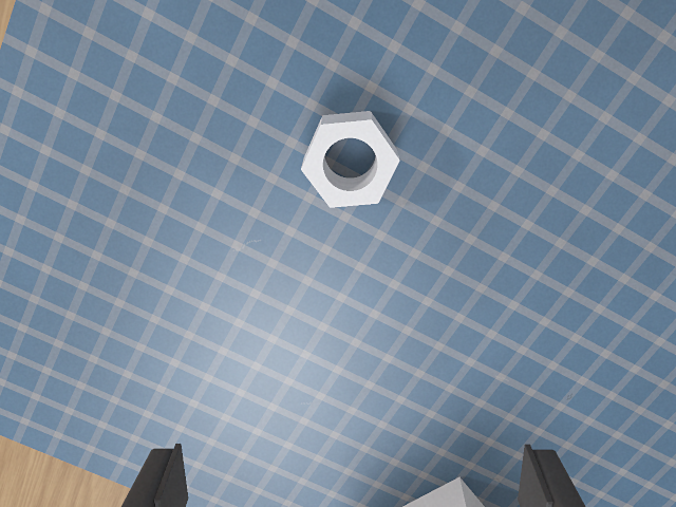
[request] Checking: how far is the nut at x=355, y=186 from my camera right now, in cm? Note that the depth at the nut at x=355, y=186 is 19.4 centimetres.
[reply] 19.4 centimetres
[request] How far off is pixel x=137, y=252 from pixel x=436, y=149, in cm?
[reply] Roughly 10.6 centimetres
